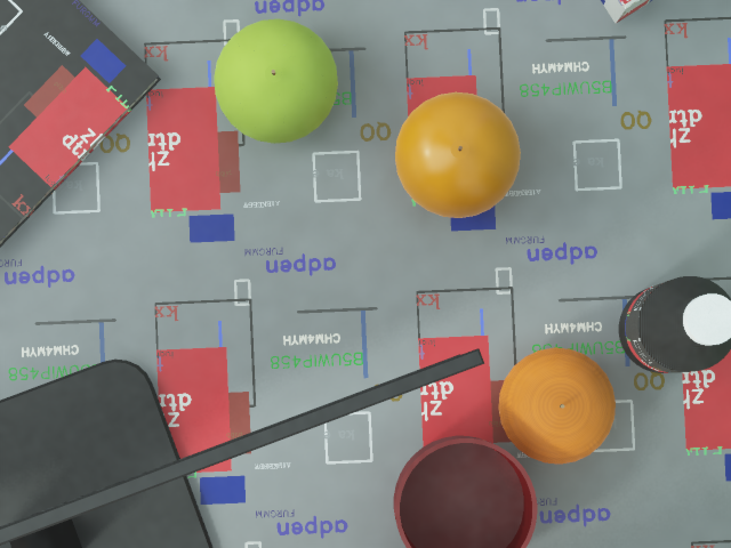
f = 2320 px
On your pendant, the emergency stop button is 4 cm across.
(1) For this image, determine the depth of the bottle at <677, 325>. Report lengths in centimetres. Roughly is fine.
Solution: approximately 140 cm
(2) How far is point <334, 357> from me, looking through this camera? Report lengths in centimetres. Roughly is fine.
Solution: approximately 159 cm
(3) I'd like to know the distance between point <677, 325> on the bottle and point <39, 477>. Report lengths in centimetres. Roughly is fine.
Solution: approximately 46 cm
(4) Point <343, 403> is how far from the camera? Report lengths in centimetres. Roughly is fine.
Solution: approximately 111 cm
